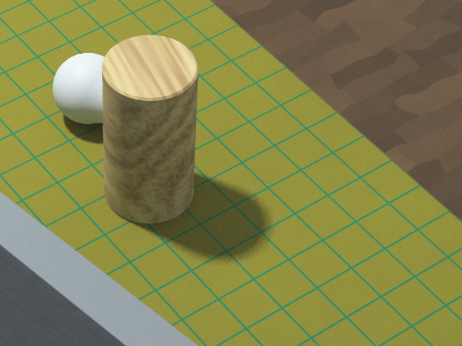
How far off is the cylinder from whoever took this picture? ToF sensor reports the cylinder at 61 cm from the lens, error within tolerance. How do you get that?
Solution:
Depth ≈ 61.0 cm (your figure)
There's nothing to calculate: the depth is 61.0 cm.
